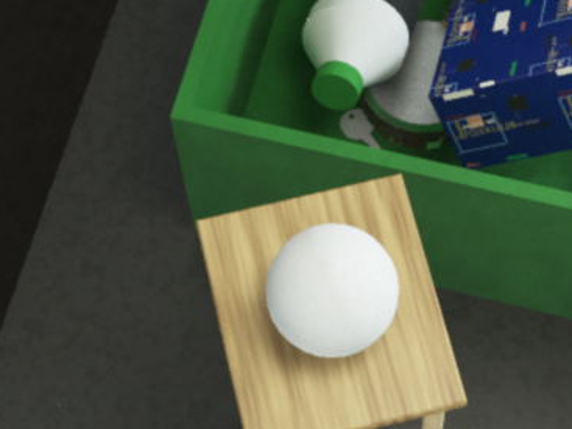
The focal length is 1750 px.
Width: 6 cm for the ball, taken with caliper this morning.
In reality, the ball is 6 cm wide.
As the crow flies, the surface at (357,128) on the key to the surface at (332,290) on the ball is 47 cm.
